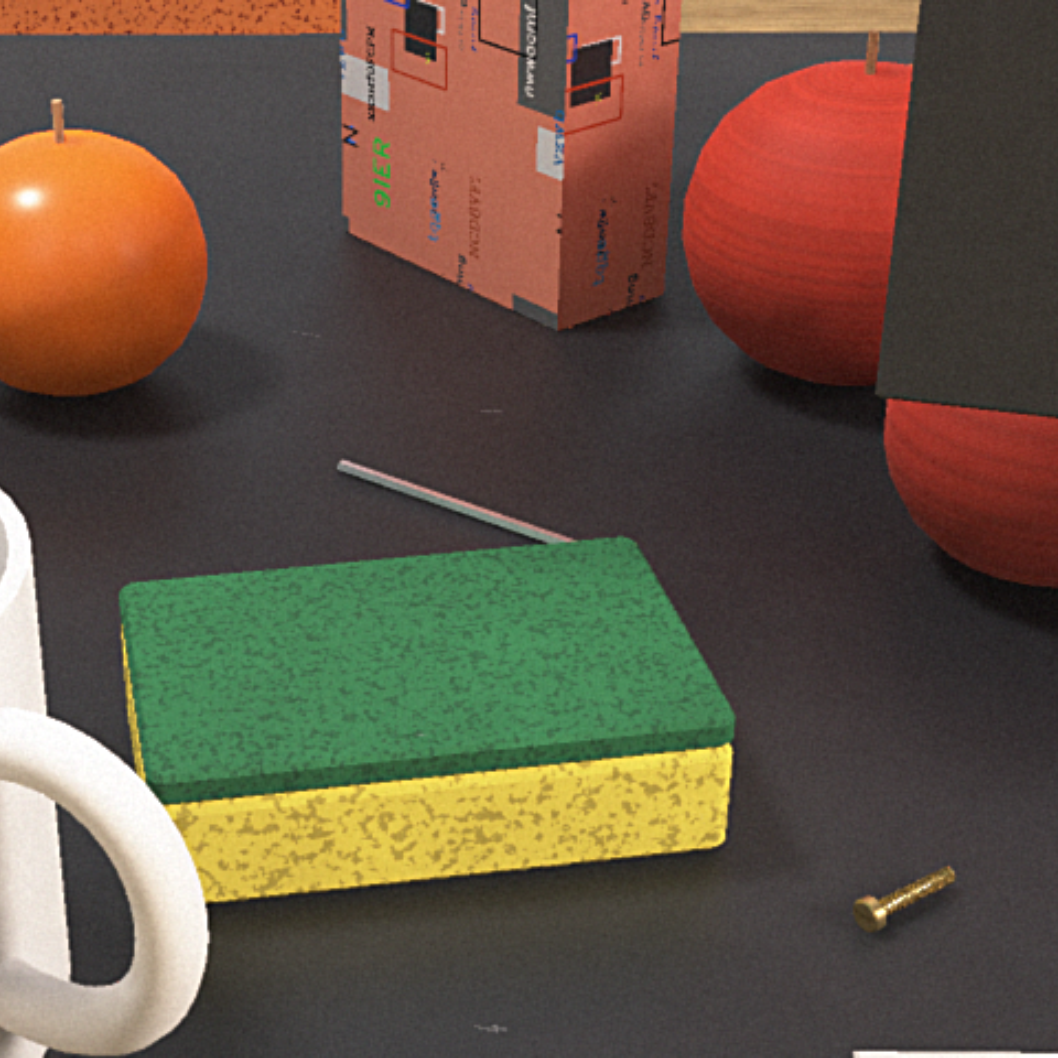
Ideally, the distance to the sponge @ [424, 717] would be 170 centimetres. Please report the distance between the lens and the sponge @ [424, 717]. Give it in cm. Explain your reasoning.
Real size ≈ 10.1 cm
Edges: (133, 747), (719, 688)
Apparent size = √((719 - 133)² + (747 - 688)²) = 589 px
Focal length ≈ 2220 px
Distance from the camera = focal length · real size / apparent size = 2220 · 10.1 / 589 = 38.1 cm
